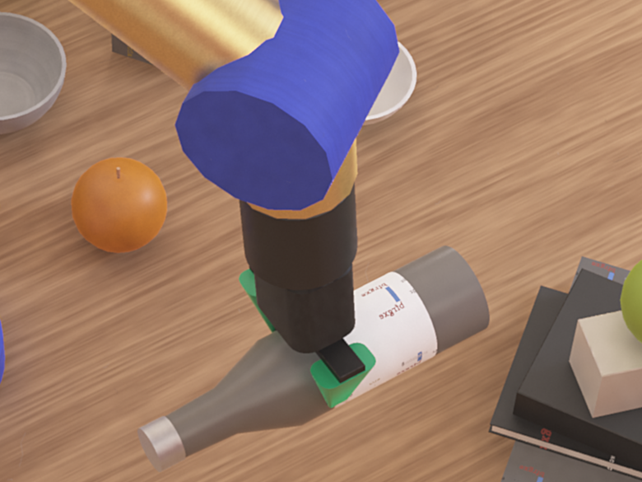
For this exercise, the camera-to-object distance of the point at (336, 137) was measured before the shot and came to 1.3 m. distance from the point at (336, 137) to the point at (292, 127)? 0.03 m
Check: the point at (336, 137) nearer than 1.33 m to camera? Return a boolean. true
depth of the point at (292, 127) 1.29 m
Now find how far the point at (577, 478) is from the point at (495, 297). 0.17 m
